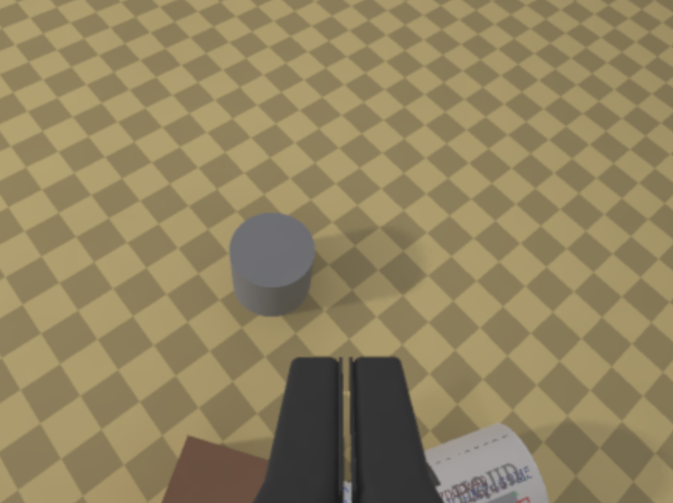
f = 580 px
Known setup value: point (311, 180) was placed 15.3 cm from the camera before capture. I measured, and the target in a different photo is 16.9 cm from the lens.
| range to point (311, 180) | 15.3 cm |
